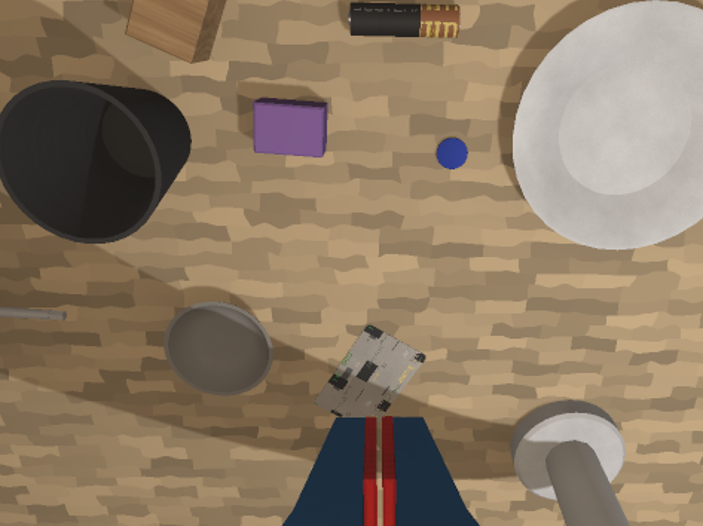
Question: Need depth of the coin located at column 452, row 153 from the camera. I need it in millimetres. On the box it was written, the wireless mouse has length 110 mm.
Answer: 392 mm

